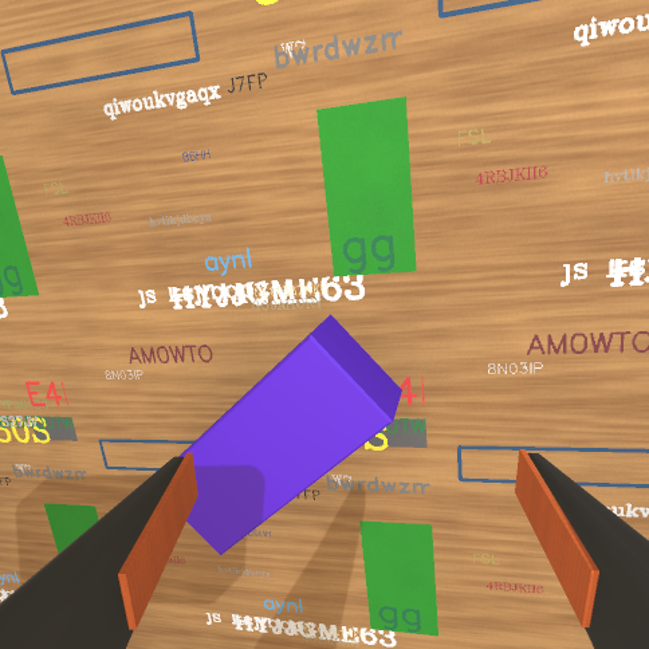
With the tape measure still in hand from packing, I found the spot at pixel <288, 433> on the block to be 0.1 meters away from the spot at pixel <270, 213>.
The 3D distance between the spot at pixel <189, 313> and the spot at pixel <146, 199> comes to 0.058 meters.
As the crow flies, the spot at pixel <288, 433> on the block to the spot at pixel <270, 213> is 0.1 meters.
